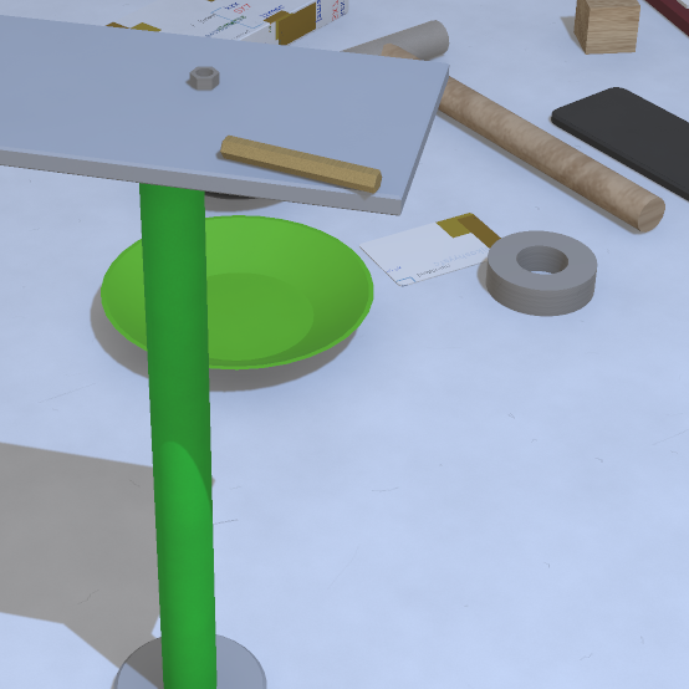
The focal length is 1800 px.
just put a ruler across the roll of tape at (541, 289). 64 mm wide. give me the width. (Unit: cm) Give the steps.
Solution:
Real size = 6.4 cm (your figure)
So the width is 6.4 cm.
